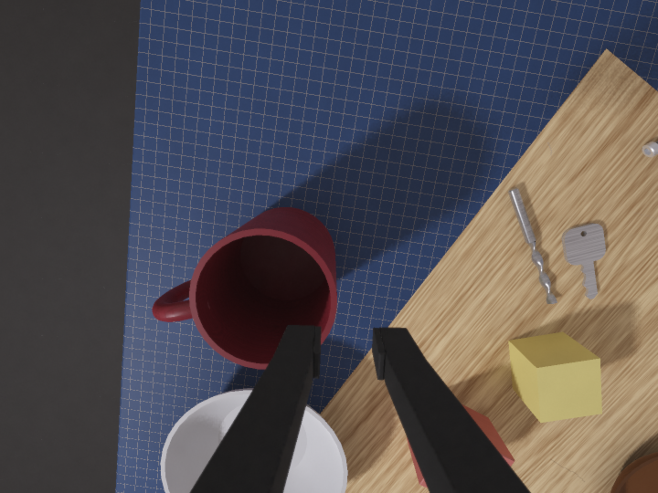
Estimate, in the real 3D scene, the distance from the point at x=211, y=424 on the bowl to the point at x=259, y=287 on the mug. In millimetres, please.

115

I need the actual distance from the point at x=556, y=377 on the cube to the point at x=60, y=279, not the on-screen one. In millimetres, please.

1286

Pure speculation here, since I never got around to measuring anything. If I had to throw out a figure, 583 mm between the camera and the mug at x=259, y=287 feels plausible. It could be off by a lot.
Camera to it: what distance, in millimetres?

277

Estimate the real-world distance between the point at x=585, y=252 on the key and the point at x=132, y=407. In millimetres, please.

357

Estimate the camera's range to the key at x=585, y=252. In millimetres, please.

270

